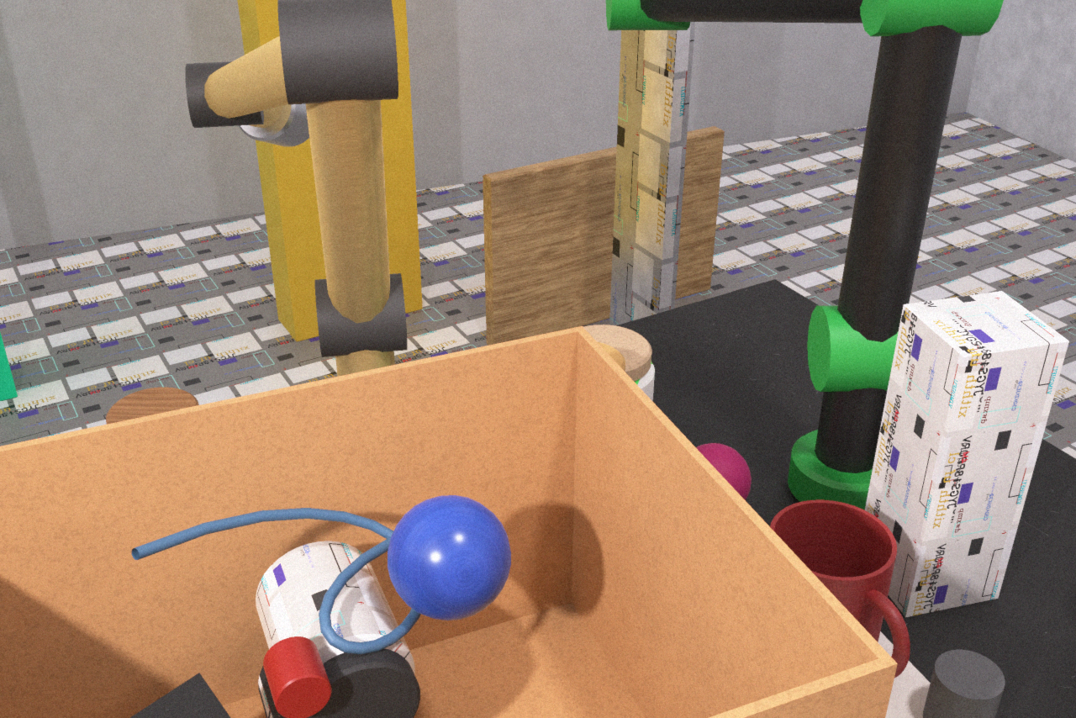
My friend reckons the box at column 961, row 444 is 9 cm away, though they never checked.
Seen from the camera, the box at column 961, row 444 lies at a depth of 72.4 cm.
